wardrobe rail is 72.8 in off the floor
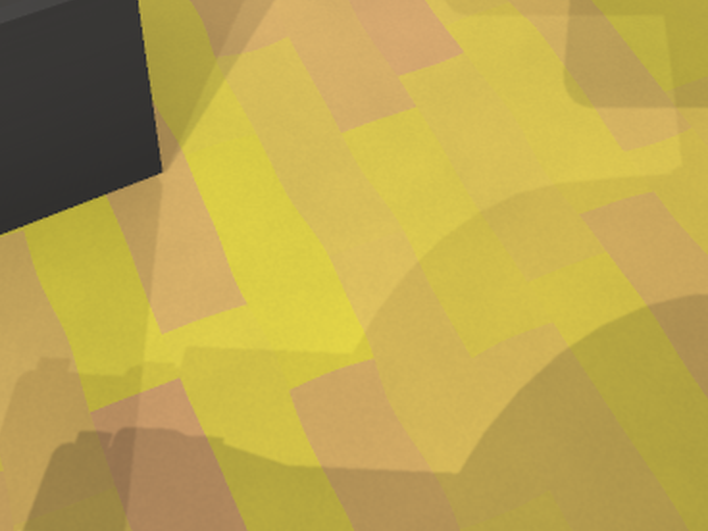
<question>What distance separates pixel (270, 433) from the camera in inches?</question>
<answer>6.1</answer>
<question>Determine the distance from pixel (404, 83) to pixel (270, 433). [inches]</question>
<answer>3.1</answer>
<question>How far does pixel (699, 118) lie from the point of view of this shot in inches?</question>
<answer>7.8</answer>
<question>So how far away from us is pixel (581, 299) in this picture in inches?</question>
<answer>6.8</answer>
